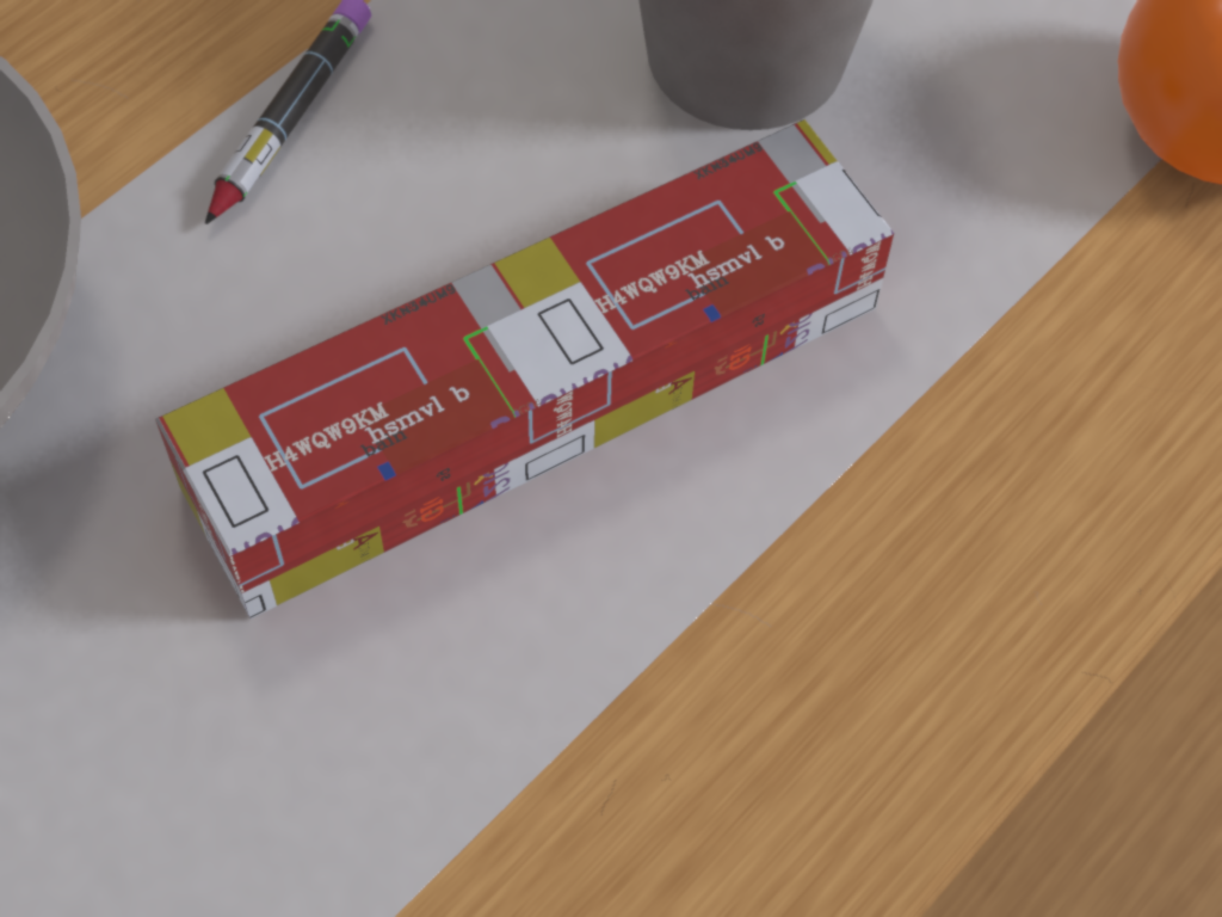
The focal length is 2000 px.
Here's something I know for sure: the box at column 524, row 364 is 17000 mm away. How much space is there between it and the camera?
I think there's been a mix-up: it looks like 530 mm, not 17000 mm.

